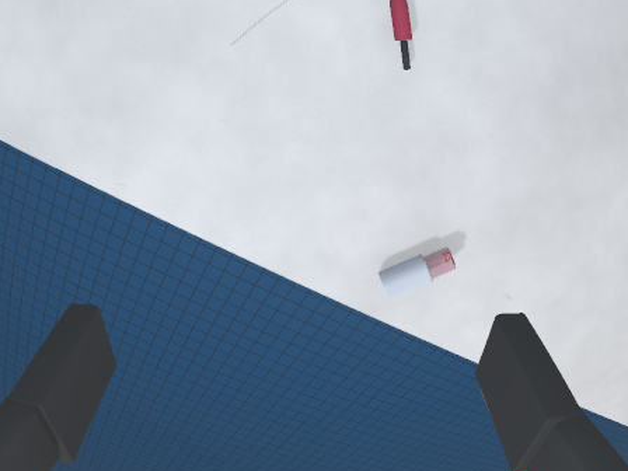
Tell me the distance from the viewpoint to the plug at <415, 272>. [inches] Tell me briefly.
That's 8.9 inches.

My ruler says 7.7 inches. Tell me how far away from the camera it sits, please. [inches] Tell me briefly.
You said it's 7.7 inches.

